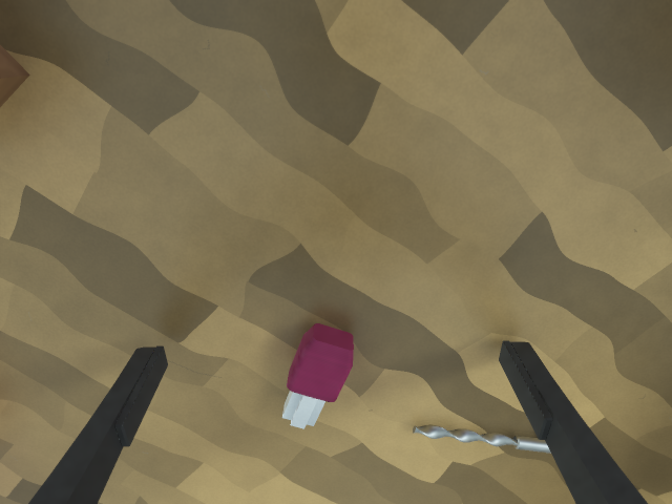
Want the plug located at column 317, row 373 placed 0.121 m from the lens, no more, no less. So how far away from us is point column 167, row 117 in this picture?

Around 0.114 m

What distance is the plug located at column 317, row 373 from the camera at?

Around 0.137 m

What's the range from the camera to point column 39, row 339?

Around 0.148 m

